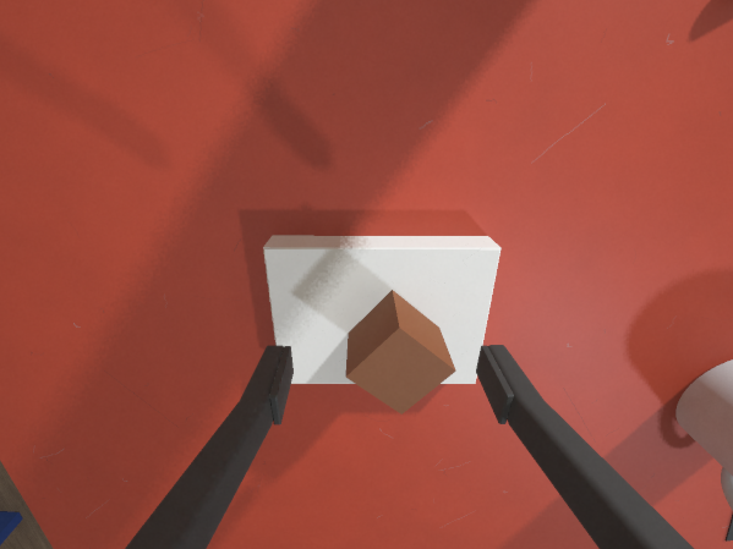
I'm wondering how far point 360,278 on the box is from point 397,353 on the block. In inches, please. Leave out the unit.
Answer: 1.8
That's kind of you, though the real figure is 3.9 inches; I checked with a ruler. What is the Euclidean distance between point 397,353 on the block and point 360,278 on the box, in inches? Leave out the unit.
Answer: 3.9
